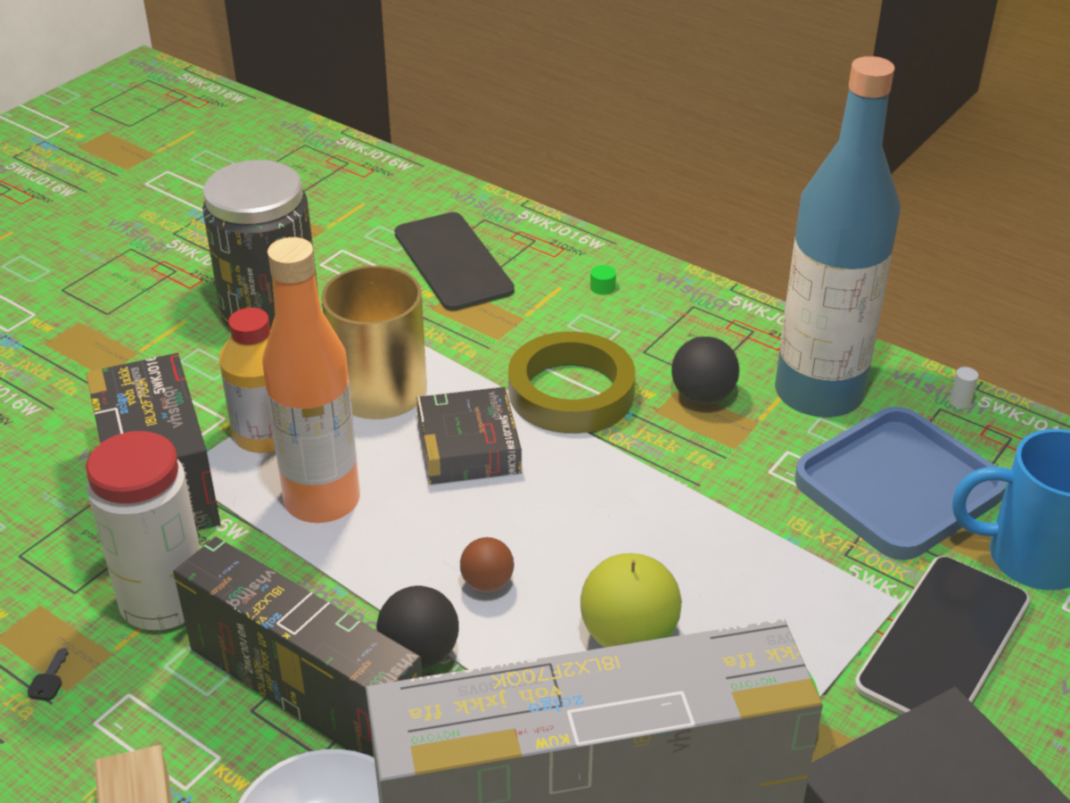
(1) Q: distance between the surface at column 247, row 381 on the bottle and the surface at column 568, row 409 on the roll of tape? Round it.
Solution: 26 cm
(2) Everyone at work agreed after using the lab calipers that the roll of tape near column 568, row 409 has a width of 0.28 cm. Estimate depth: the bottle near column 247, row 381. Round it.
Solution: 113 cm
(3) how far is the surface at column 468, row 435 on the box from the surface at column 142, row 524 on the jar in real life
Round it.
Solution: 29 cm
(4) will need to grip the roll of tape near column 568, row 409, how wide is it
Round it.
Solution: About 10 cm, going by the photo. Is 0.28 cm a typo?
